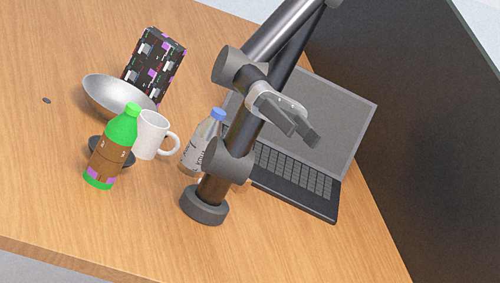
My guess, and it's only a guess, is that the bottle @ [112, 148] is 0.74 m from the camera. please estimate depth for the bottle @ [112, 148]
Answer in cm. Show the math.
True span ≈ 6.0 cm
Edges: (100, 138), (129, 152)
Span in pixels = √((129 − 100)² + (152 − 138)²) = 32 px
Focal length ≈ 1660 px
Depth = focal length × true span / span in pixels = 1660 × 6.0 / 32 = 311.2 cm
